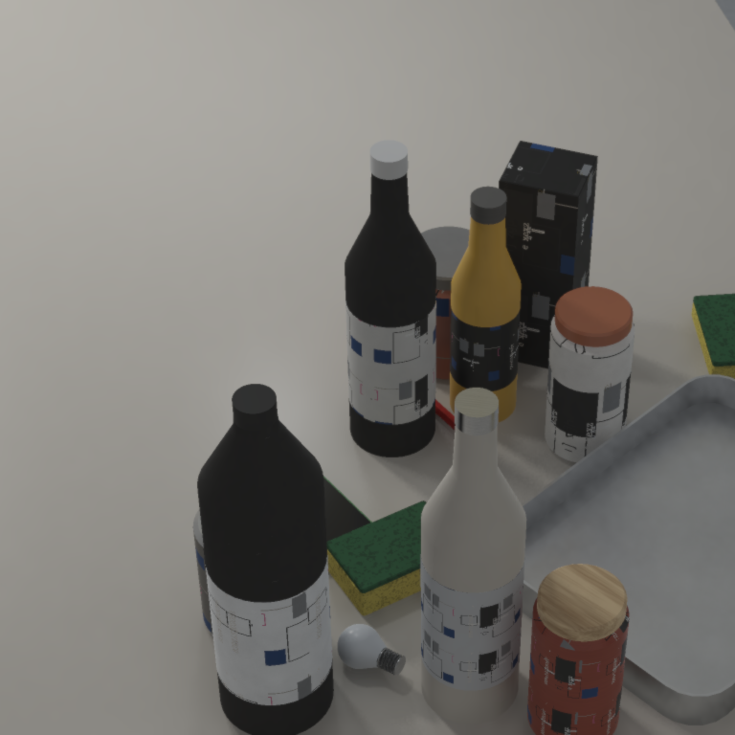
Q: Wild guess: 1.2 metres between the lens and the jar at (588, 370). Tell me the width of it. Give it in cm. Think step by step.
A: Depth ≈ 167.5 cm
Edges: (548, 370), (629, 378)
Size in pixels = √((629 − 548)² + (378 − 370)²) = 81 px
Focal length ≈ 1980 px
Real size = depth × size in pixels ÷ focal length = 167.5 × 81 ÷ 1980 = 6.9 cm
